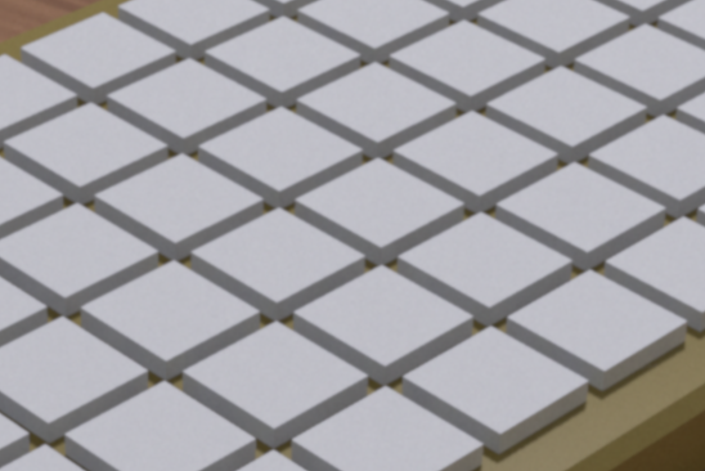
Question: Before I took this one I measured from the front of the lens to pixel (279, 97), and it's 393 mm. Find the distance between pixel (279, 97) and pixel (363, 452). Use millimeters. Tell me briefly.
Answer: 84 mm

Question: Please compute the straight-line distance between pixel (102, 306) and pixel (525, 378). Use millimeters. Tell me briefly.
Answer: 53 mm

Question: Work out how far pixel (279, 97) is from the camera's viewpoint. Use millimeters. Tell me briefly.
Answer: It's 393 mm.

